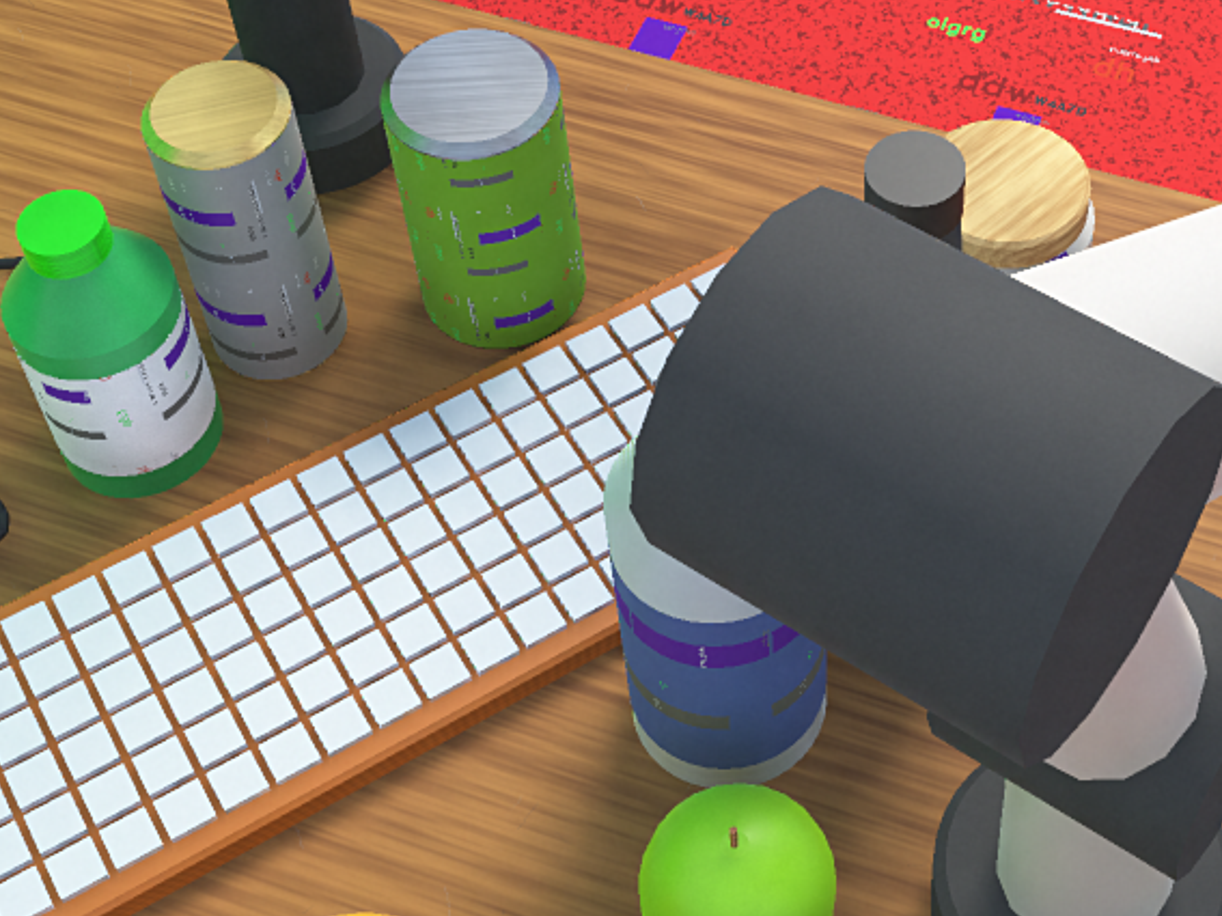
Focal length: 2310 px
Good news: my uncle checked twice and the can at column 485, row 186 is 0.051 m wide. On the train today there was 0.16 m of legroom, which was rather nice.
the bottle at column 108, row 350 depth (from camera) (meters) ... 0.649
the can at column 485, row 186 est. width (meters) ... 0.051
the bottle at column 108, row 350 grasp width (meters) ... 0.048
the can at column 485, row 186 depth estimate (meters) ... 0.675
